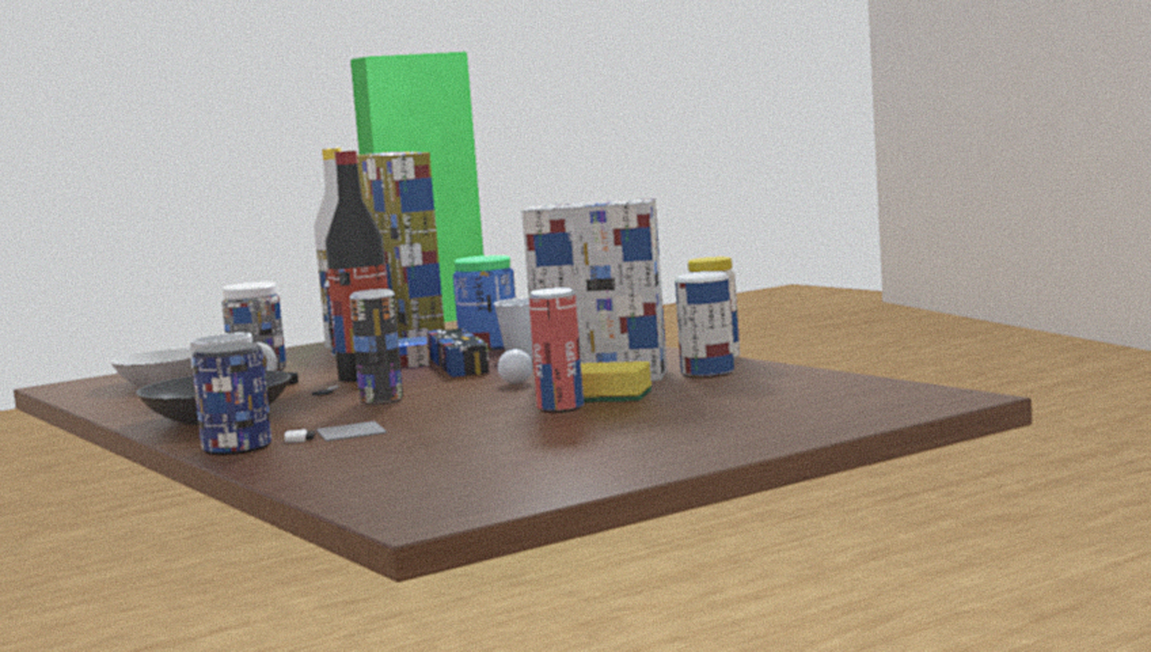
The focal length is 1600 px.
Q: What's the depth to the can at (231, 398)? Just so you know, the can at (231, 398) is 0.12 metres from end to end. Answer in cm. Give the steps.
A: Real span = 12.0 cm (given)
Opposite edges: (226, 345), (237, 454)
Span in the image = sqrt((237 - 226)^2 + (454 - 345)^2) = 110 px
Depth = focal length * real span / span in the image = 1600 * 12.0 / 110 = 174.5 cm
